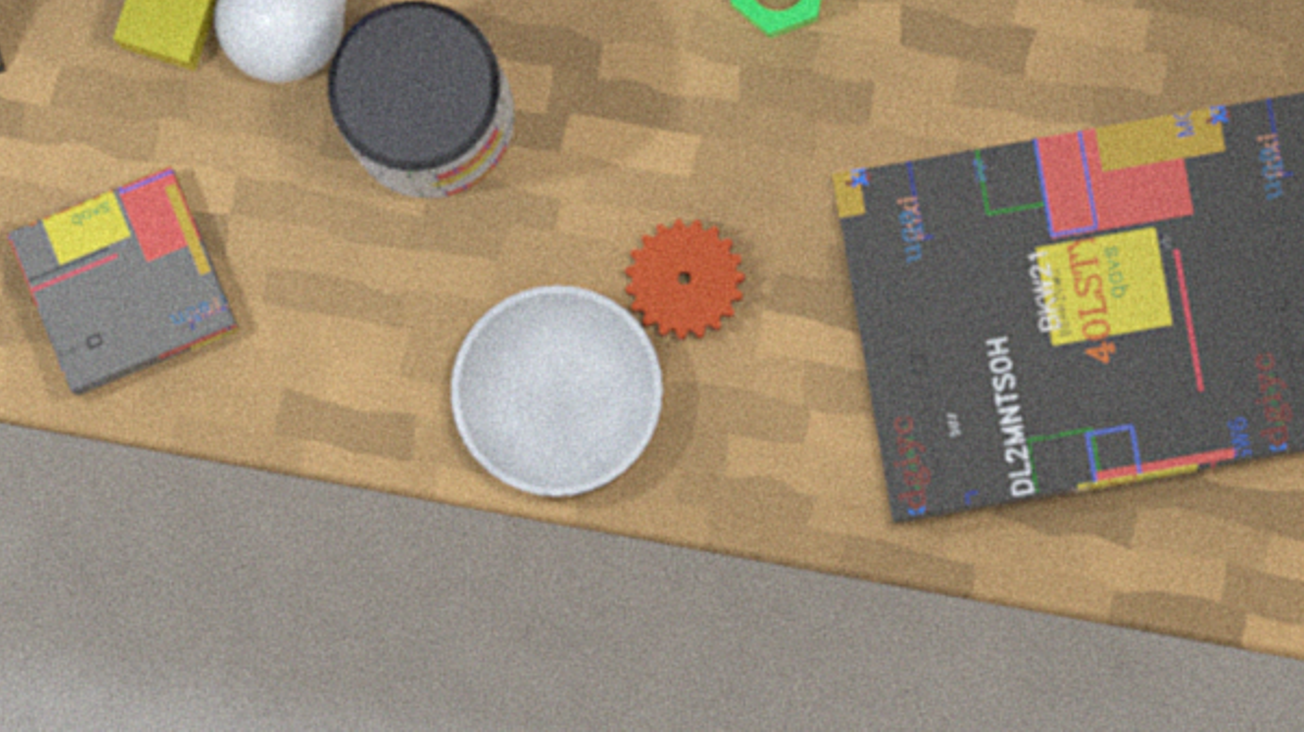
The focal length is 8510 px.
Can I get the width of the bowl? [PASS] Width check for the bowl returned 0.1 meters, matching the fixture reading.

In reality, the bowl is 0.1 meters wide.

